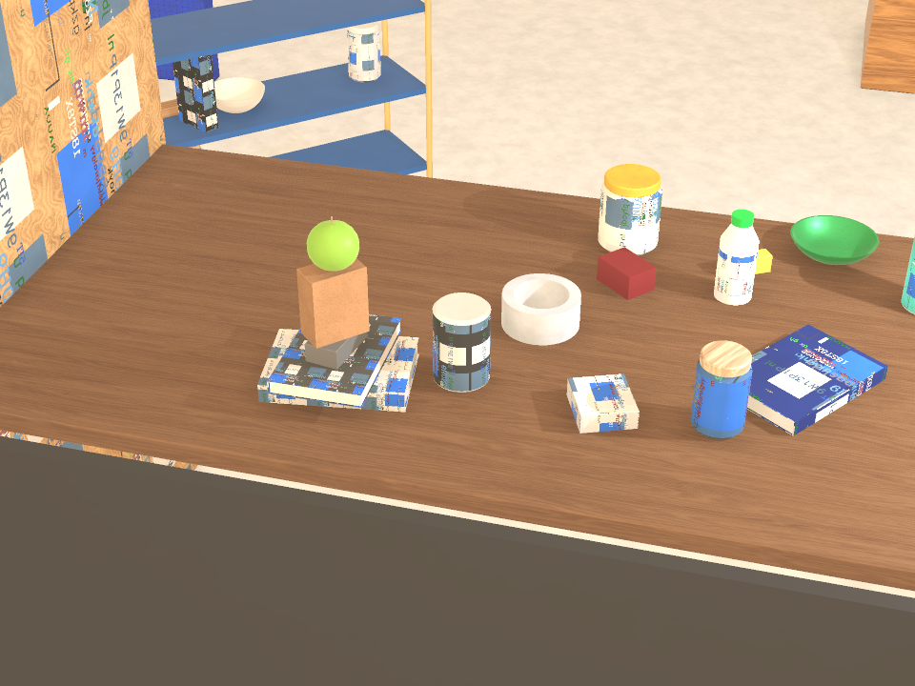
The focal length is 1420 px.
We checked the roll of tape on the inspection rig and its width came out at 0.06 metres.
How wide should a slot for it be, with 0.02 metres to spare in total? Going by the figure you gave, it's 0.08 metres.
